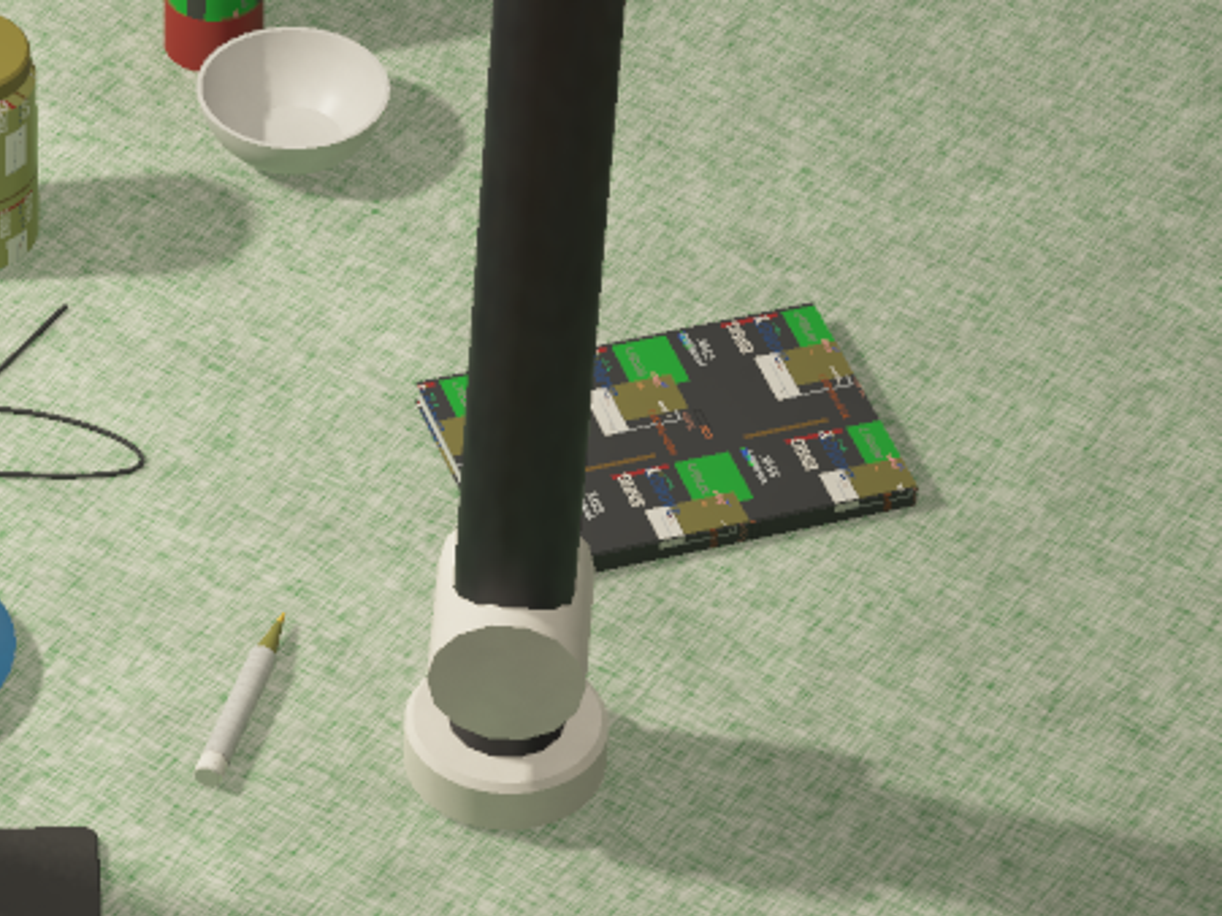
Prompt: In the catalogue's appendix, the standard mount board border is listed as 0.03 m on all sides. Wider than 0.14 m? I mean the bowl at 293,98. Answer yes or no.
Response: No

